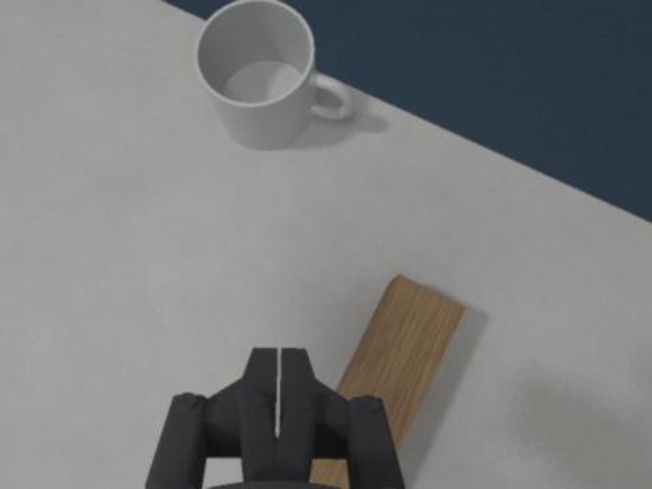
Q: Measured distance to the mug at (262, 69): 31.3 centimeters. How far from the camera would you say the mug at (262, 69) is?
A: 31.3 centimeters
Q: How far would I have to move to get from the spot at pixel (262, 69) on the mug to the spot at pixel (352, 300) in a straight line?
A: 17 centimeters
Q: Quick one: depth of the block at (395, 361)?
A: 24 centimeters
